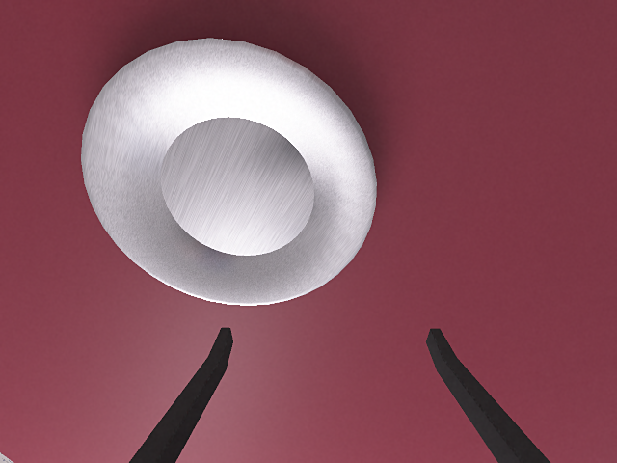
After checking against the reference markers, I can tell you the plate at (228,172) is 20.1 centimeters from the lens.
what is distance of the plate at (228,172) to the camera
20.1 centimeters.
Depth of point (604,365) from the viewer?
Around 33.4 centimeters.
